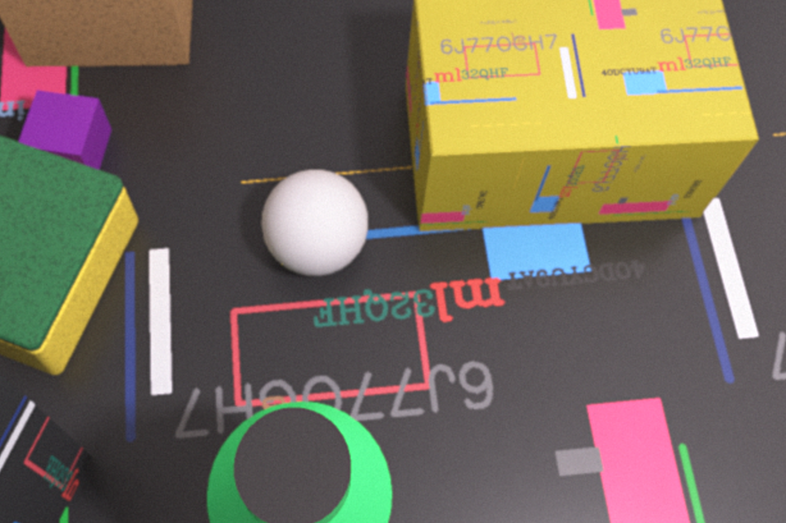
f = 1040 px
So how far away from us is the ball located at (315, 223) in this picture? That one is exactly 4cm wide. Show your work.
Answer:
True size = 4.0 cm, as given
Opposite edges: (263, 223), (366, 223)
Size in the image = 366 - 263 = 103 px
Depth = focal length * true size / size in the image = 1040 * 4.0 / 103 = 40.4 cm
